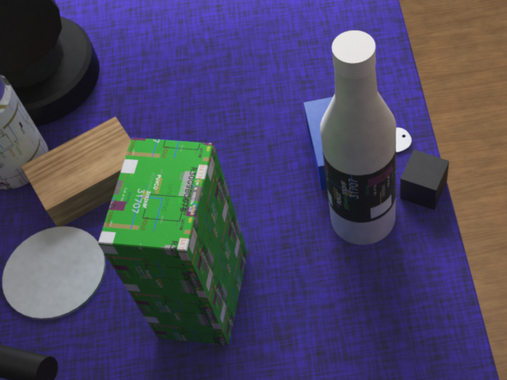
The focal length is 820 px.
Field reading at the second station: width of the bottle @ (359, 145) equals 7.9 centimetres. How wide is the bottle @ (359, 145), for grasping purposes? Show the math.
Real size = 7.9 cm (your figure)
So the width is 7.9 cm.
